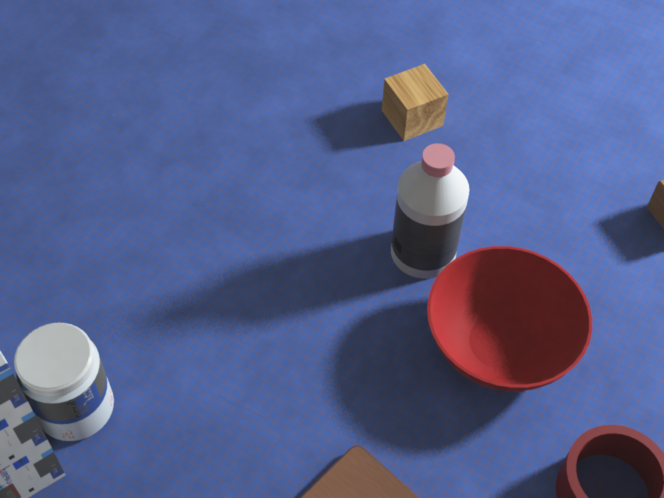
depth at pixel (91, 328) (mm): 1016
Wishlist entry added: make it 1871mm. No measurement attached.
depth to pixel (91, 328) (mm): 1016
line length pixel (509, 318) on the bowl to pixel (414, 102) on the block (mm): 268
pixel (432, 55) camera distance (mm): 1241
